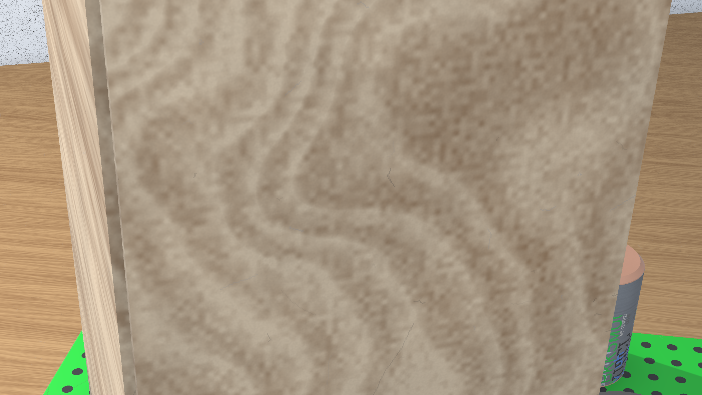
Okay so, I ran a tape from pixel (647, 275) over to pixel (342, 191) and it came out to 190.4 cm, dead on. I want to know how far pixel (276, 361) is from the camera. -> Pixel (276, 361) sits 24.1 cm from the camera.
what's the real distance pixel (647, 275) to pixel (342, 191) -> Measured in 3D, the distance from pixel (647, 275) to pixel (342, 191) is 190.4 cm.
